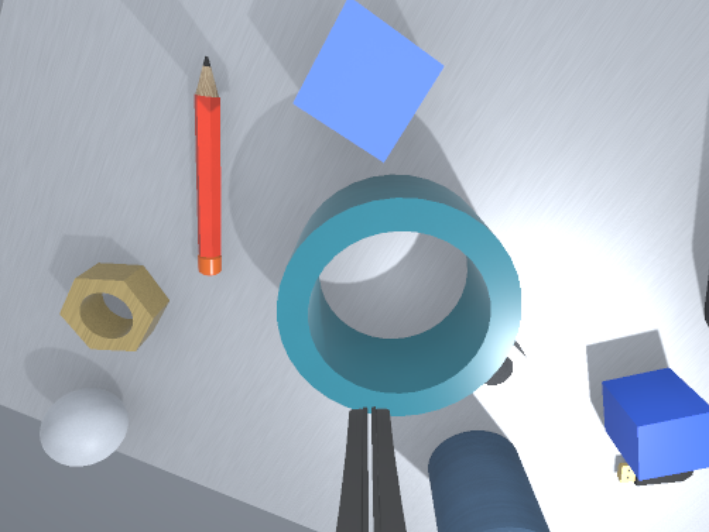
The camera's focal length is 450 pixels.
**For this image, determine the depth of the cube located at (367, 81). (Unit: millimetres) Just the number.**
162

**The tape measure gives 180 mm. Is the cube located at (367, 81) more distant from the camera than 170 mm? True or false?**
True.

